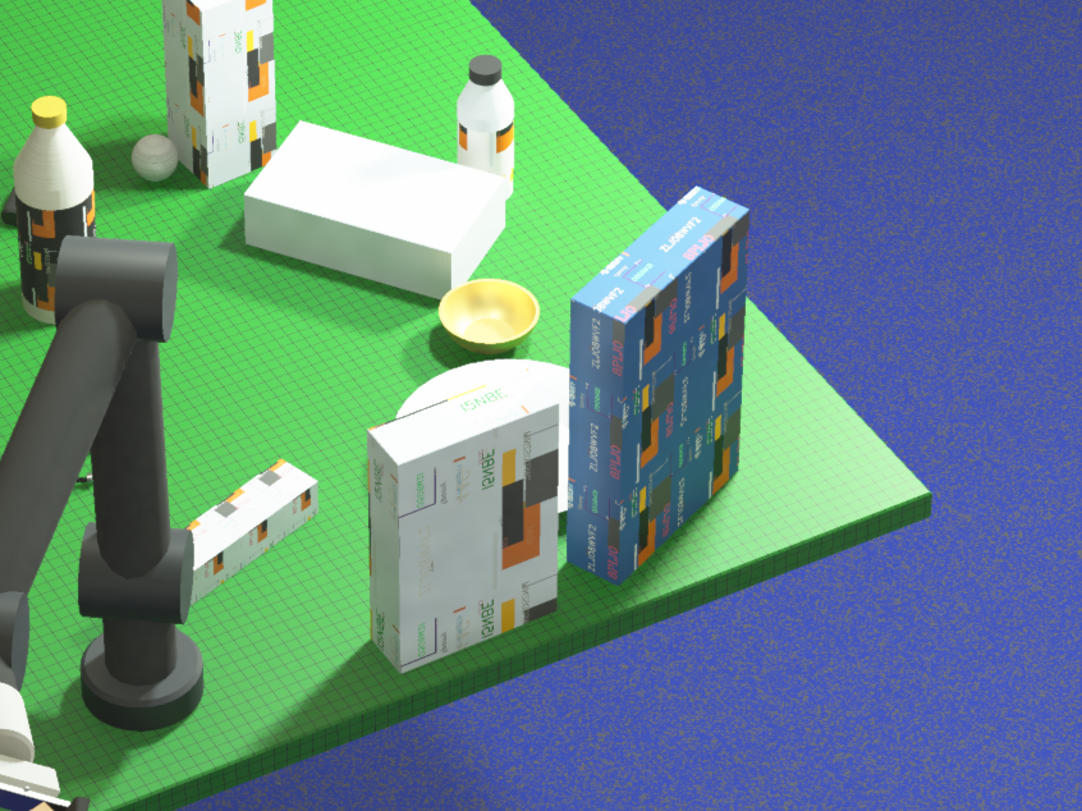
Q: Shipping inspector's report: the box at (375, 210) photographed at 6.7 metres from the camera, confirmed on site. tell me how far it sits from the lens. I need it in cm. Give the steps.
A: Distance from the camera = 670.0 cm (as stated)
So the depth is 670.0 cm.
